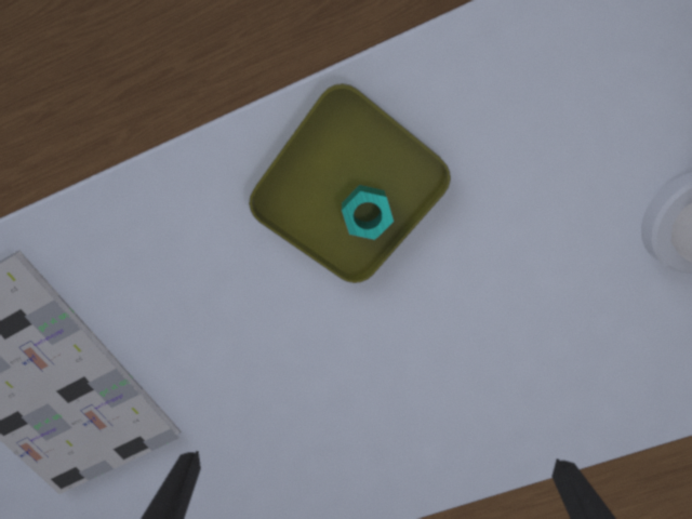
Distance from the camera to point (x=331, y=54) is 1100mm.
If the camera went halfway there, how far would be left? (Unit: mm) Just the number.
550

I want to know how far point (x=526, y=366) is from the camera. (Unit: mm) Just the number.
562

